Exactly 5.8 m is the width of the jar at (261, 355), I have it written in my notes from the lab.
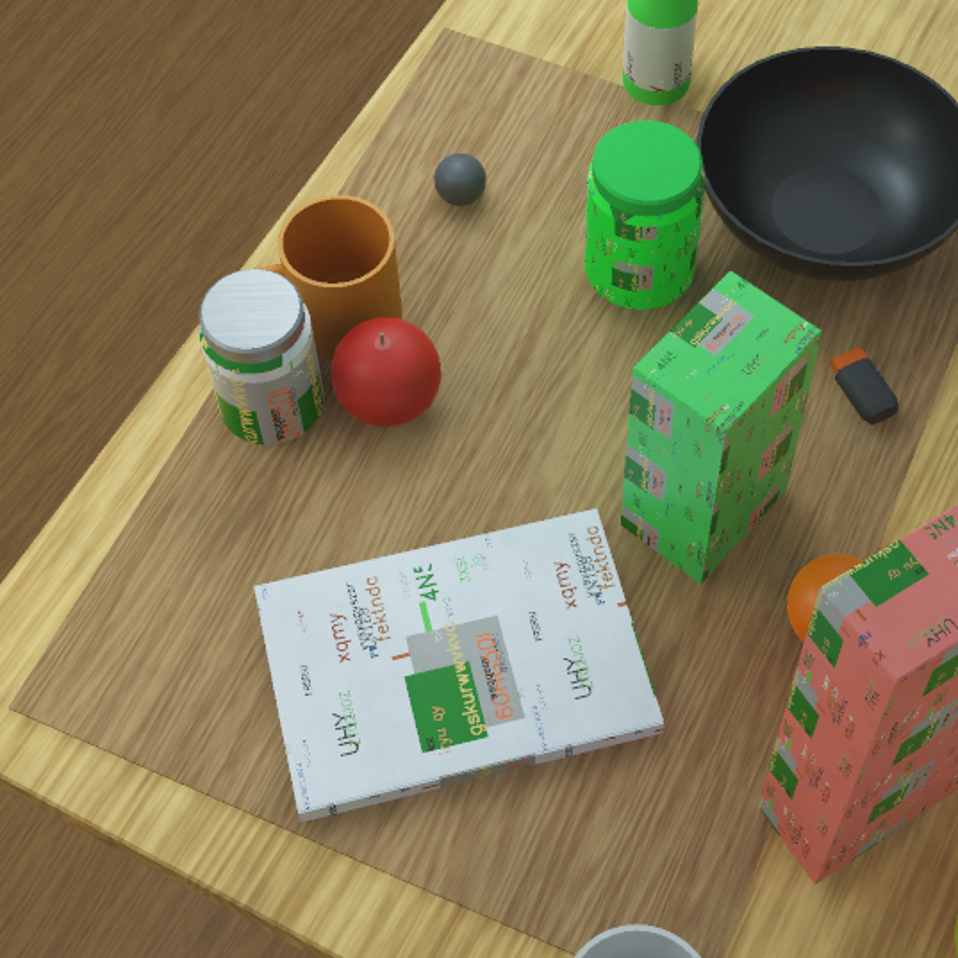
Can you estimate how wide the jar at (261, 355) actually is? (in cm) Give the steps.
5.8 m can't be right, so I'll go by the picture.
Depth ≈ 110.9 cm
Endpoints: (209, 369), (315, 343)
Size in the image = √((315 − 209)² + (369 − 343)²) = 109 px
Focal length ≈ 1840 px
Physical size = depth × size in the image ÷ focal length = 110.9 × 109 ÷ 1840 = 6.6 cm
